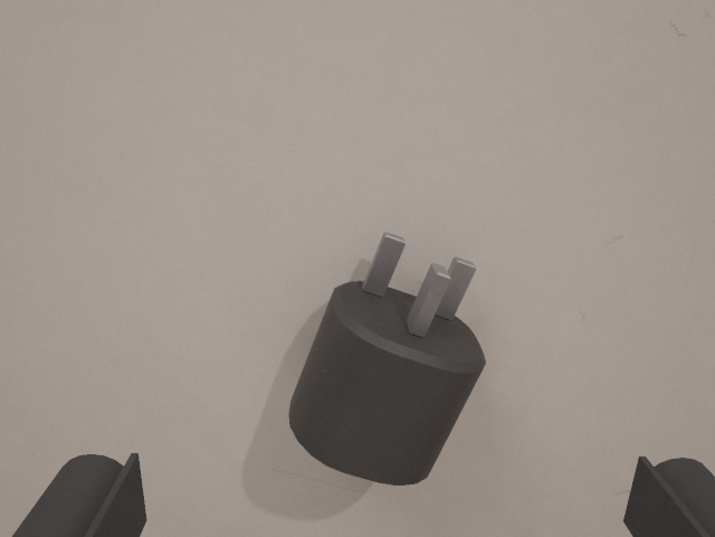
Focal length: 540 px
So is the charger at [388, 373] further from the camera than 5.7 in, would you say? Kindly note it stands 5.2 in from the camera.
no
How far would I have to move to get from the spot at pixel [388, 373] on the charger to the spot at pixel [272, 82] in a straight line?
about 3.3 in
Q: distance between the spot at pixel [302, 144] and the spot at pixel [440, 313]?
about 2.5 in
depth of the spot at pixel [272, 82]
about 5.8 in
